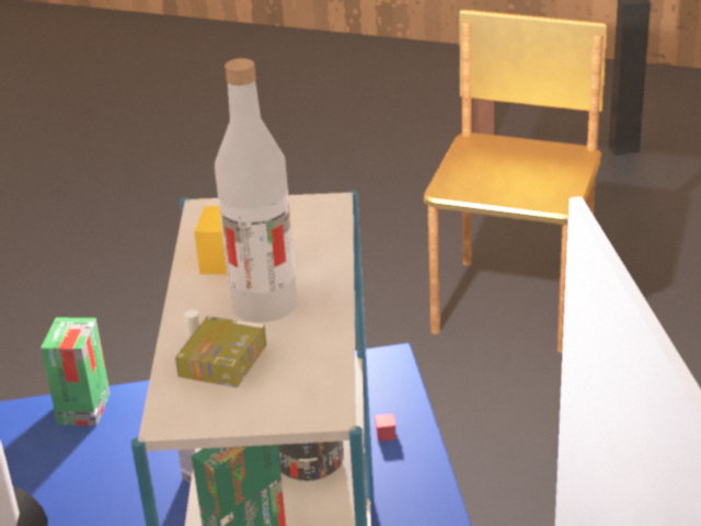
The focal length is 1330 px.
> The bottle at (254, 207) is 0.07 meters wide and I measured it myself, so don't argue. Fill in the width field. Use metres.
0.07
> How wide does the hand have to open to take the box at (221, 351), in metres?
0.07
